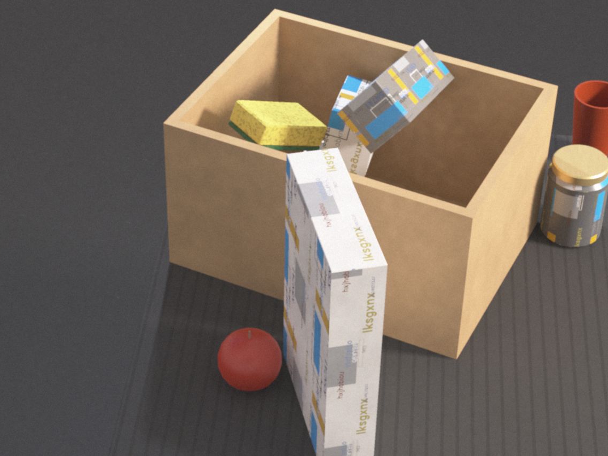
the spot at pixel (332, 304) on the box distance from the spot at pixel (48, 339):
1.3 m
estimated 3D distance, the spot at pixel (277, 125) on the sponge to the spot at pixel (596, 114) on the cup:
0.5 m
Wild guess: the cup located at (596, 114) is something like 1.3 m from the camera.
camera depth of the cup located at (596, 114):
2.1 m
